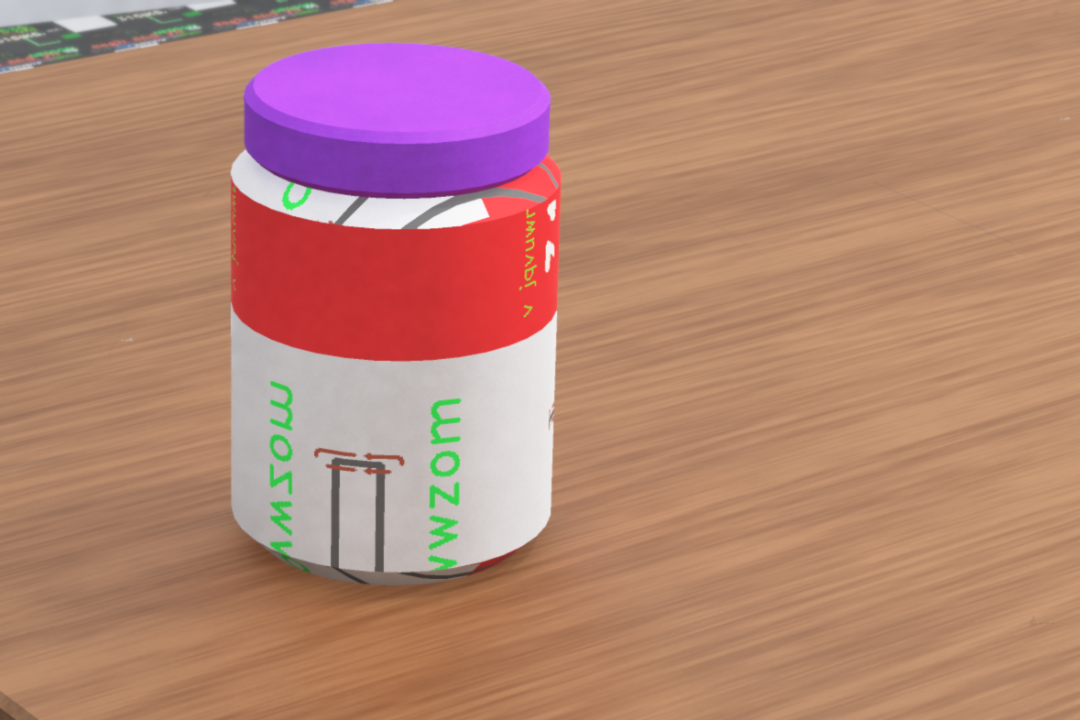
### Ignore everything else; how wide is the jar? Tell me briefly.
The width across the jar works out to 71 mm.

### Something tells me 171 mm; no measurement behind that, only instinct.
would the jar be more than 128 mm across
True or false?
False

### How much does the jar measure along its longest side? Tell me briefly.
The span of the jar along its longest direction is 122 mm.

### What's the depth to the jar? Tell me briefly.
The camera sees the jar at a depth of 818 mm.

